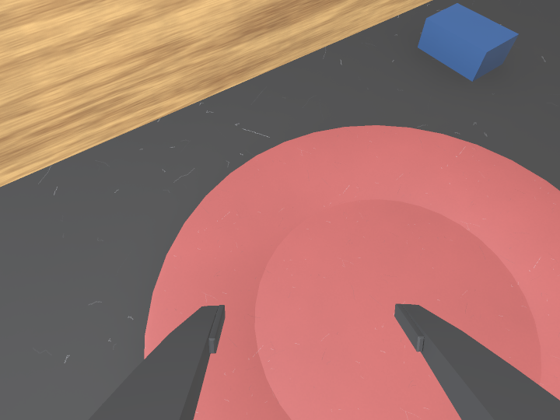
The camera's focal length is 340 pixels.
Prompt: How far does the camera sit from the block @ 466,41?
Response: 241 millimetres.

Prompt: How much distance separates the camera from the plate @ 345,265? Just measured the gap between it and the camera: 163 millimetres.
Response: 163 millimetres.

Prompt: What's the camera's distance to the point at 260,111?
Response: 228 millimetres.

